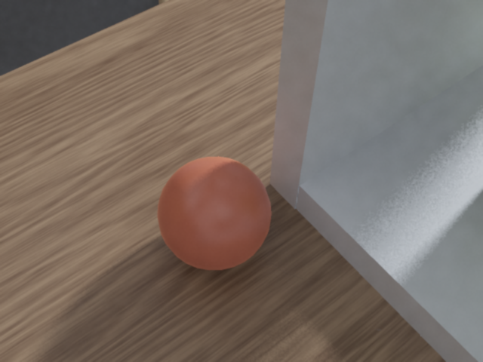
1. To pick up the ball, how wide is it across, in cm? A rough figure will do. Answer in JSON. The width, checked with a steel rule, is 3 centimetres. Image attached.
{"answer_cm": 3}
